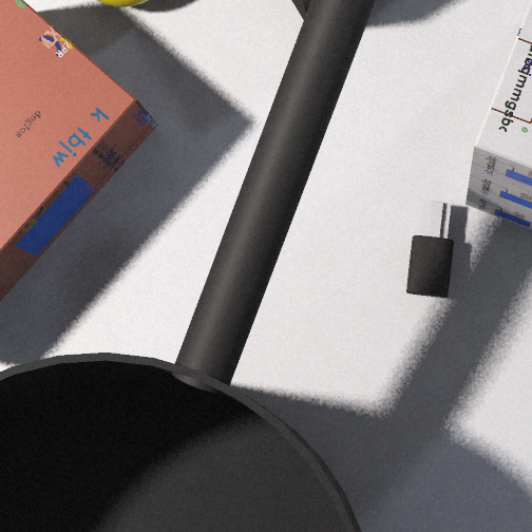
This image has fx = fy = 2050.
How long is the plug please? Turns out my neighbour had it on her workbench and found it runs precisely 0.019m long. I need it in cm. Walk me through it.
Physical size = 1.9 cm (as stated)
There's nothing to calculate: the length is 1.9 cm.
